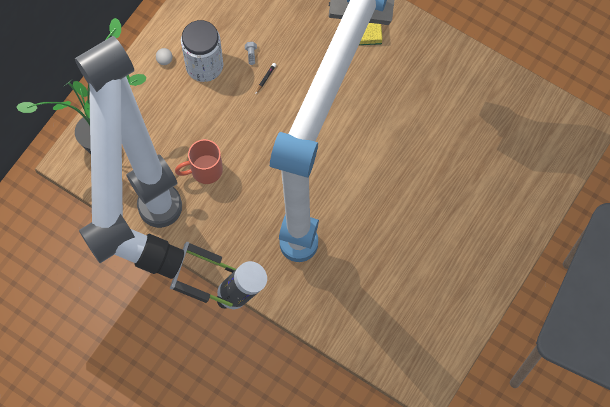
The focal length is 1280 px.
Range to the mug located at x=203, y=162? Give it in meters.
Roughly 2.95 m.
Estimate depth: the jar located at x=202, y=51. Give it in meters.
Roughly 2.88 m.
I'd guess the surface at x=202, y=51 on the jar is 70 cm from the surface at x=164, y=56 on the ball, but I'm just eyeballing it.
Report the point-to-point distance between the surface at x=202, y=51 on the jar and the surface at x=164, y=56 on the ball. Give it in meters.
Roughly 0.16 m.
